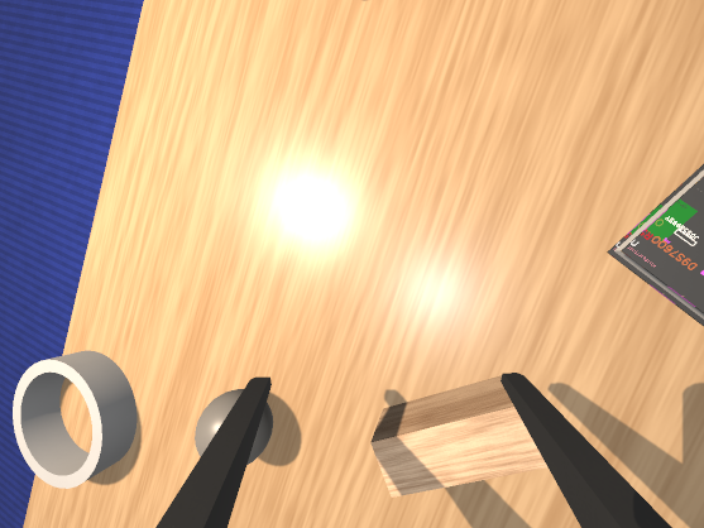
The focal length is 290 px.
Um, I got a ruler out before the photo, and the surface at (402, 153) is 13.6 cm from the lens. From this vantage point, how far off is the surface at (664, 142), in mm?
About 108 mm
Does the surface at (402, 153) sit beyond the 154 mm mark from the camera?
No
